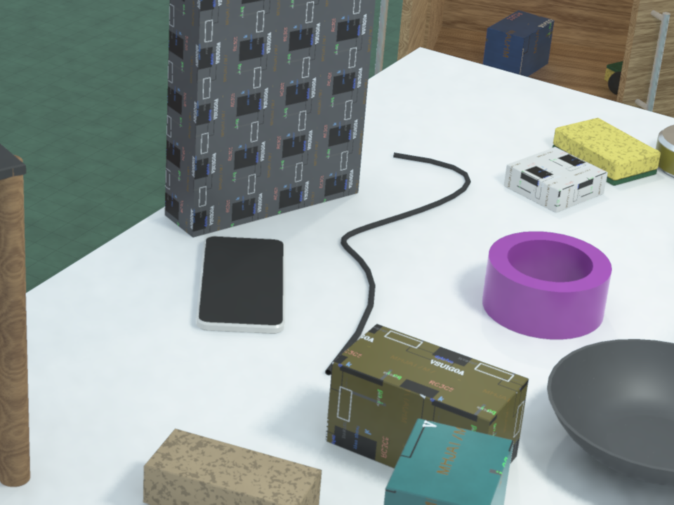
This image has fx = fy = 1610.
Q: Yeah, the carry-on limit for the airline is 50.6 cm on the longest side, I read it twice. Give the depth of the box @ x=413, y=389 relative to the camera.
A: Roughly 117.1 cm
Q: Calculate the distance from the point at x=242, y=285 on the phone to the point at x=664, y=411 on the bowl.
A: Roughly 38 cm
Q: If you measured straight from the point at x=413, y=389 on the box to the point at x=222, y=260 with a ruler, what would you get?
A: Roughly 33.3 cm
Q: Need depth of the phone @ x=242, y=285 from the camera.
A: Roughly 141.2 cm
